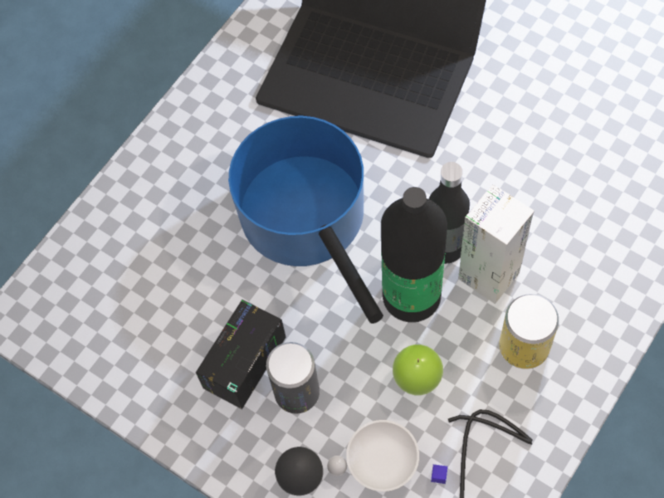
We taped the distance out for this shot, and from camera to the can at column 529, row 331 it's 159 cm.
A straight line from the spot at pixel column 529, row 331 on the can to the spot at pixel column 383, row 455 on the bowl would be 27 cm long.
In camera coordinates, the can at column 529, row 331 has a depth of 159 cm.
